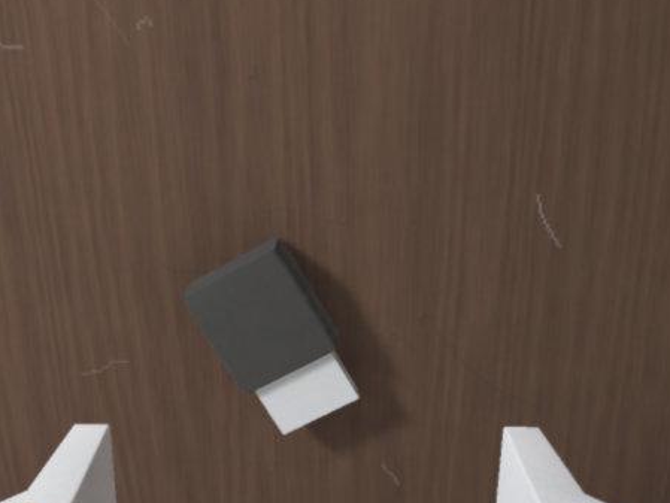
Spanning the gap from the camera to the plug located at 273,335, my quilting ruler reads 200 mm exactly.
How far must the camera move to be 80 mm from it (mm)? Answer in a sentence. That comes to 120 mm.
